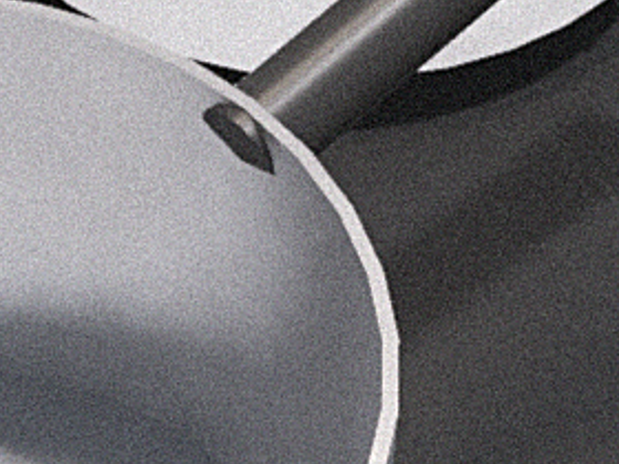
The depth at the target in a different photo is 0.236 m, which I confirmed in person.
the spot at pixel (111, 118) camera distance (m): 0.773
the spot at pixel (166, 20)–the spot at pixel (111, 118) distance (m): 0.134
